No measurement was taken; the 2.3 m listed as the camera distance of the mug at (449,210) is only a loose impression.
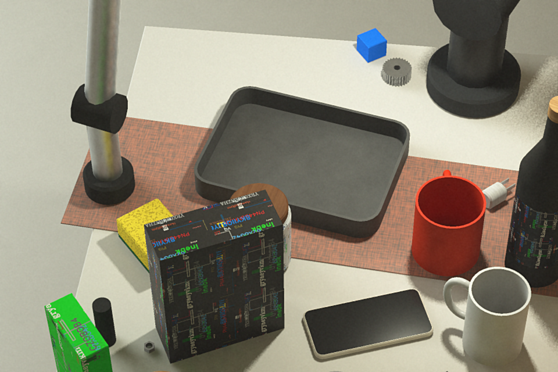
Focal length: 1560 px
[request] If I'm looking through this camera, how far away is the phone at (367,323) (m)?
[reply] Depth: 1.99 m.
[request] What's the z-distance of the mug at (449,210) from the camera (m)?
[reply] That's 2.08 m.
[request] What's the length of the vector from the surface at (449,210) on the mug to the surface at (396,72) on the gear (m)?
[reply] It comes to 0.29 m.
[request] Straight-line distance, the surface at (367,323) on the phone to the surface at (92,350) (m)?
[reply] It comes to 0.4 m.
